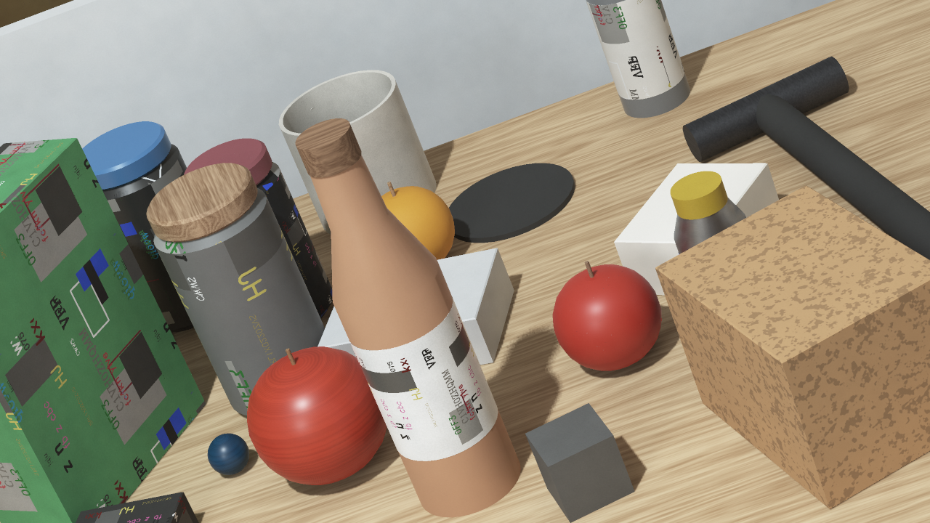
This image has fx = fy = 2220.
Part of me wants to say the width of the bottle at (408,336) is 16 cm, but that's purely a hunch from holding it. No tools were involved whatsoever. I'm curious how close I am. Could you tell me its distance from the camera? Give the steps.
Physical size ≈ 5.9 cm
Endpoints: (349, 338), (451, 294)
Apparent size = sqrt((451 - 349)^2 + (338 - 294)^2) = 111 px
Depth = focal length * physical size / apparent size = 2220 * 5.9 / 111 = 118.0 cm
